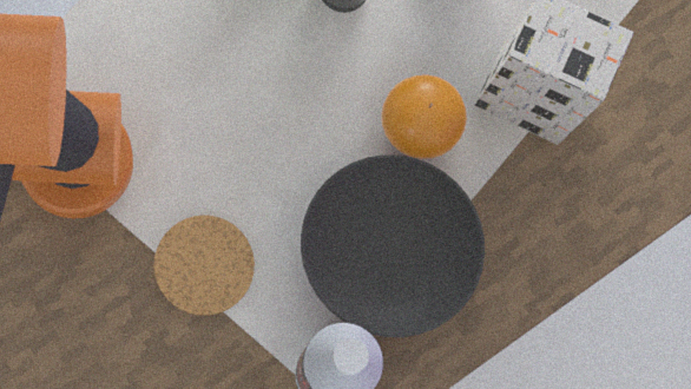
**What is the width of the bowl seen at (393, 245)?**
0.18 meters.

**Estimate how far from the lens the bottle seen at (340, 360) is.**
1.23 meters.

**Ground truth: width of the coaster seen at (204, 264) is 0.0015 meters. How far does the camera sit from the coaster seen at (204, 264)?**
1.45 meters.

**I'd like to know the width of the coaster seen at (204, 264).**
I think there's been a mix-up: it looks like 0.1 meters, not 0.0015 meters.

